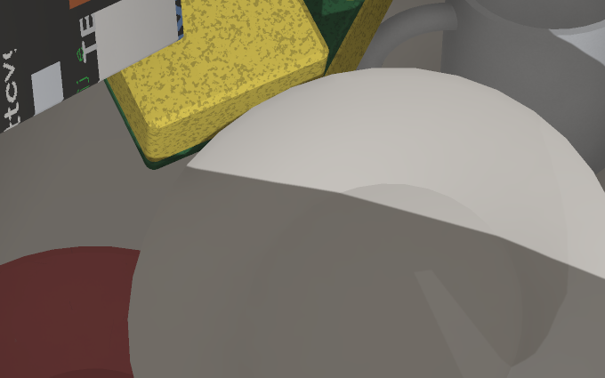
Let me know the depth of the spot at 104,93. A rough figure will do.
34 in.

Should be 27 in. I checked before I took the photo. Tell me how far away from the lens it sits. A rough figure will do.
27 in.

